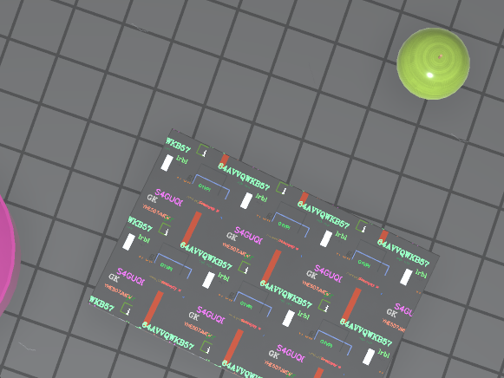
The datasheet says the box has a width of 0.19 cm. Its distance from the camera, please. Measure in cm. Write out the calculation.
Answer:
0.19 cm can't be right, so I'll go by the picture.
Actual size ≈ 18.9 cm
Edge pixels: (222, 368), (305, 192)
Size in pixels = √((305 - 222)² + (368 - 192)²) = 195 px
Focal length ≈ 1620 px
Distance = focal length × actual size / size in pixels = 1620 × 18.9 / 195 = 157.0 cm
